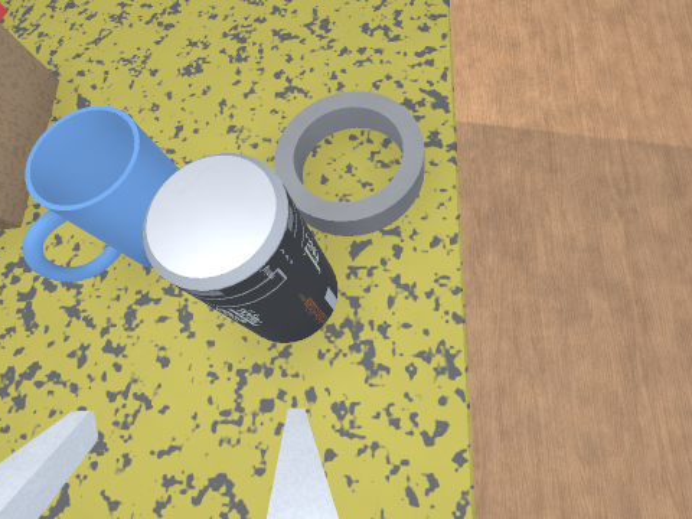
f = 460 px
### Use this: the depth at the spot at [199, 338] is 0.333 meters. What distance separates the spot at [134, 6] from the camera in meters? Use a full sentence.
The distance between the lens and the spot at [134, 6] is 0.475 meters.

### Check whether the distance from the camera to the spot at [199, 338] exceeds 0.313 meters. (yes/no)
yes

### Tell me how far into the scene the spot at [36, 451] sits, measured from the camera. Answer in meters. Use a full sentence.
The spot at [36, 451] is at a depth of 0.109 meters.

